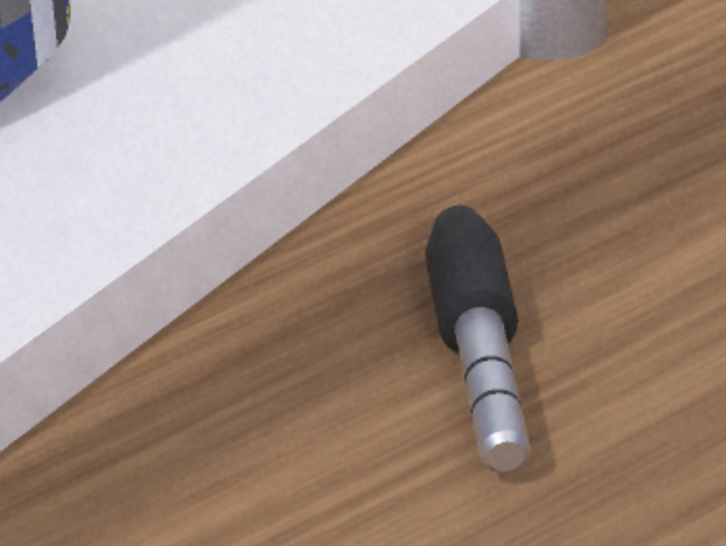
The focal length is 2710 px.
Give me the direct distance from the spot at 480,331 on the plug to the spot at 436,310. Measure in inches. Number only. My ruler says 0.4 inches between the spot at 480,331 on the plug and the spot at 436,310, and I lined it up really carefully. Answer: 0.4
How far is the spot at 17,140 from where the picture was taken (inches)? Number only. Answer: 14.3
